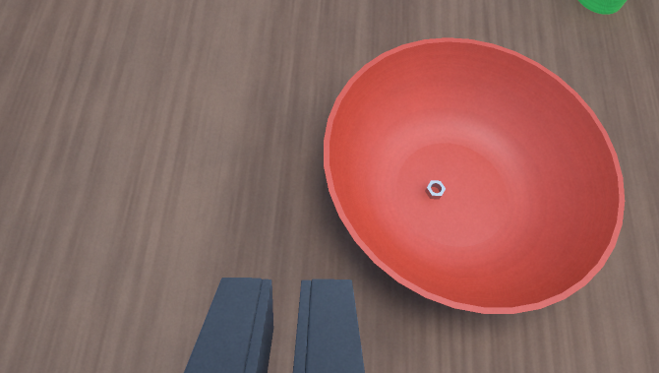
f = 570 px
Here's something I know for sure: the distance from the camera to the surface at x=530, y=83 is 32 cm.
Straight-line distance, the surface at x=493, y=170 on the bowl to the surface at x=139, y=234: 20 cm.
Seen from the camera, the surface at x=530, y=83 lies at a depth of 32 cm.
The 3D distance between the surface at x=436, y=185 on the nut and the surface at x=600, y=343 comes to 12 cm.
